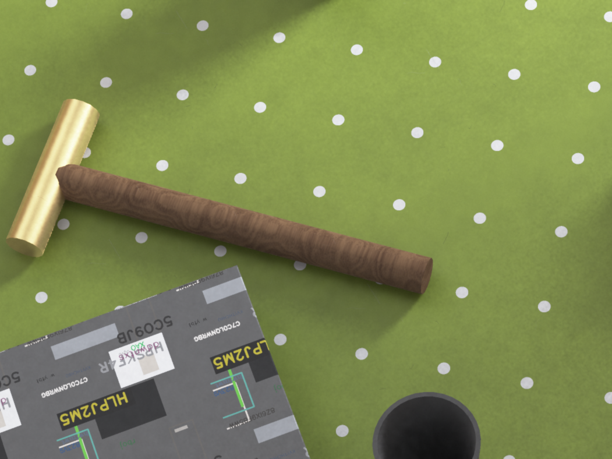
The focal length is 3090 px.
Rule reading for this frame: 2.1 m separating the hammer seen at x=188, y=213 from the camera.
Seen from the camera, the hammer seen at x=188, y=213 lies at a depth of 2.1 m.
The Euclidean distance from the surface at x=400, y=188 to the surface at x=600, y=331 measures 0.2 m.
